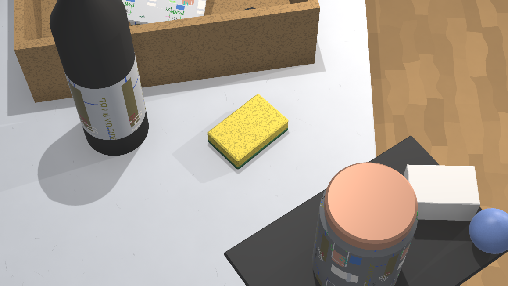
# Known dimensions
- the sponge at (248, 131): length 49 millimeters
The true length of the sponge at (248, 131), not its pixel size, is 49 millimeters.
